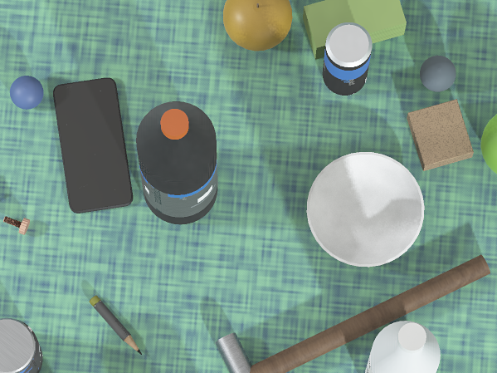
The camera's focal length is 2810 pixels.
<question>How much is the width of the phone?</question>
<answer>Approximately 0.07 metres.</answer>
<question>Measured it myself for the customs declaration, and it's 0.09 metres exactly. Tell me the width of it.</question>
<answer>0.09 metres</answer>
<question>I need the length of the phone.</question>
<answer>0.19 metres end to end.</answer>
